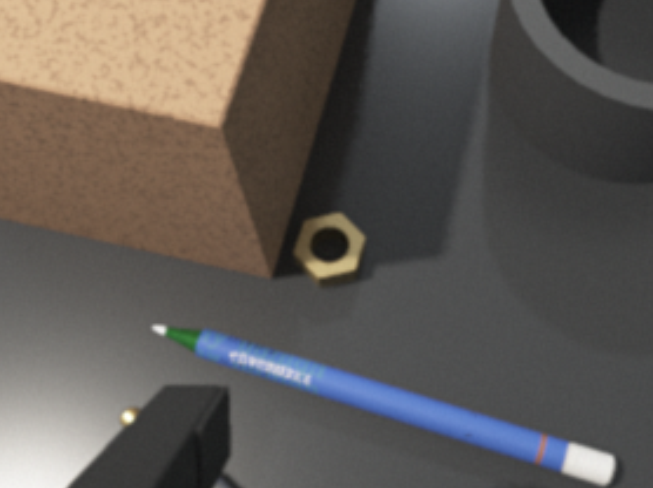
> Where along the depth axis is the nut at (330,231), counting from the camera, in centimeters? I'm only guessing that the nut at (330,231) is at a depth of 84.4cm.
Around 28.1cm
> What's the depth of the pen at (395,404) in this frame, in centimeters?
Around 25.8cm
